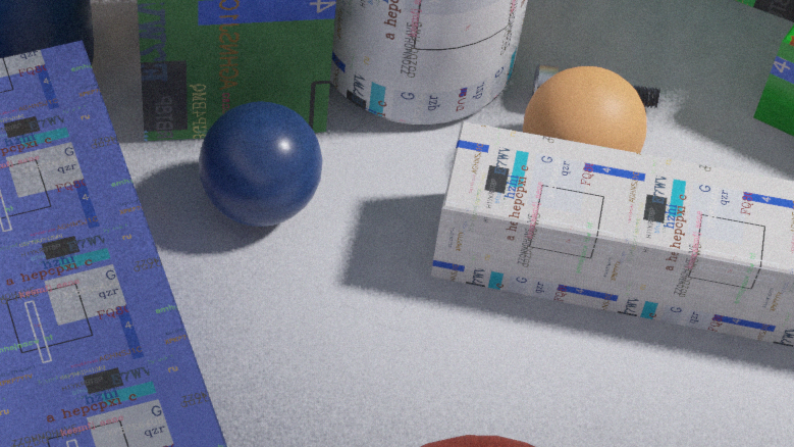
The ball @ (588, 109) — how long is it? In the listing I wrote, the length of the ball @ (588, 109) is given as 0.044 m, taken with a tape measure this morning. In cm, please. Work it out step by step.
Actual size = 4.4 cm, as given
So the length is 4.4 cm.
